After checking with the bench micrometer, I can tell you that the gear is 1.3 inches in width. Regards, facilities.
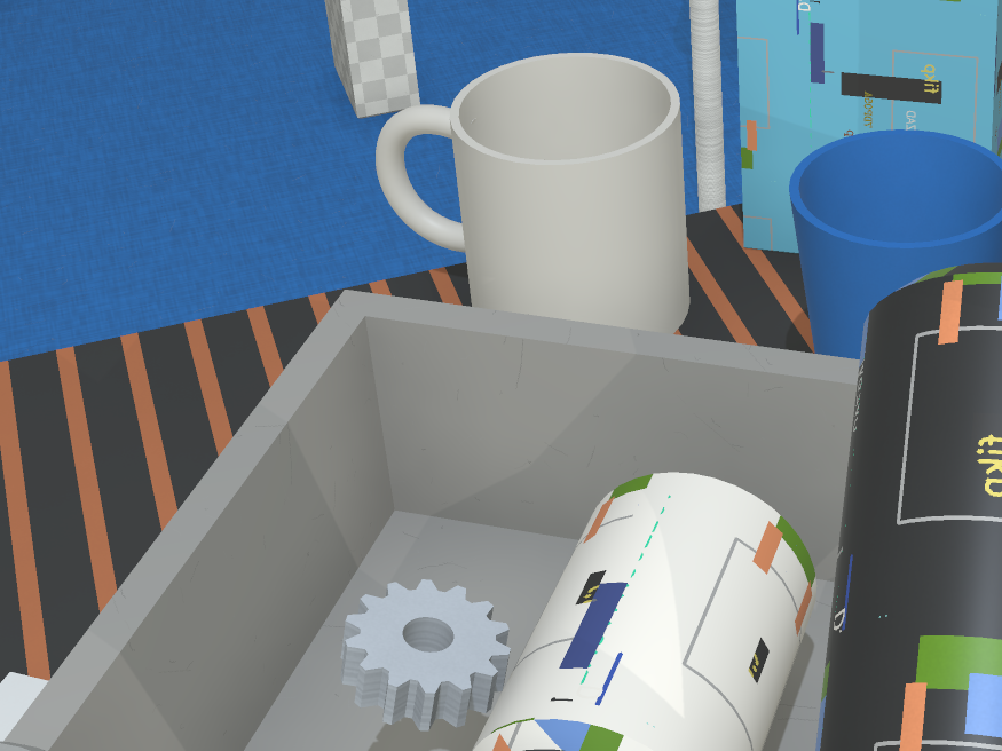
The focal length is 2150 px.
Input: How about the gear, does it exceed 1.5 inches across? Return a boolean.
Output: False
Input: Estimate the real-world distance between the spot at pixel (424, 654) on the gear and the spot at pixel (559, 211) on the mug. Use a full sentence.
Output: A string stretched from the spot at pixel (424, 654) on the gear to the spot at pixel (559, 211) on the mug would measure 7 inches.
